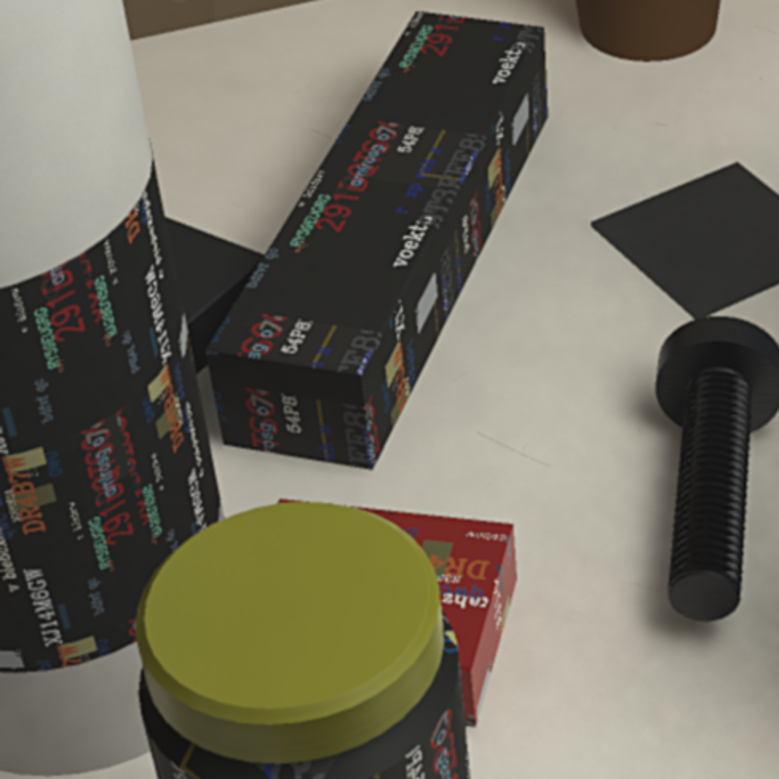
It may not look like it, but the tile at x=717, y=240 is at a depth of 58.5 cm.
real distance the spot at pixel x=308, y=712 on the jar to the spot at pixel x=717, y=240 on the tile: 29.7 cm
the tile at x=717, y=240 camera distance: 58.5 cm
